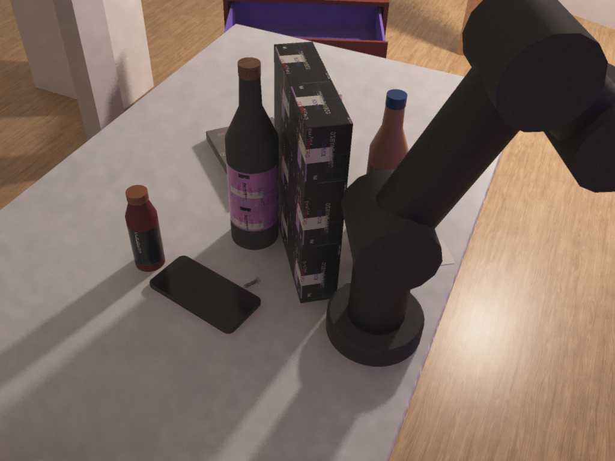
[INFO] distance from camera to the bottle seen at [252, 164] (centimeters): 86.5
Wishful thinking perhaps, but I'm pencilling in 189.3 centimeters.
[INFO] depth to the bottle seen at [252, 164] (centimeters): 86.5
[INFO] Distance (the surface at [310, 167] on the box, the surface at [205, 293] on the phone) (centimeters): 27.6
